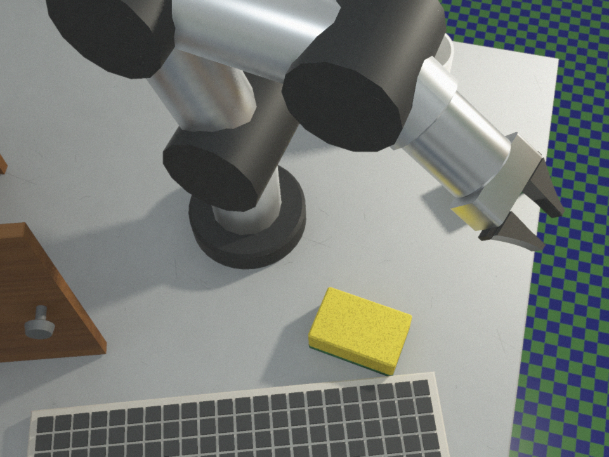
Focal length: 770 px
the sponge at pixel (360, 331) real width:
2.7 in
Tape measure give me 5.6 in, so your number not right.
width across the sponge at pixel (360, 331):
5.6 in
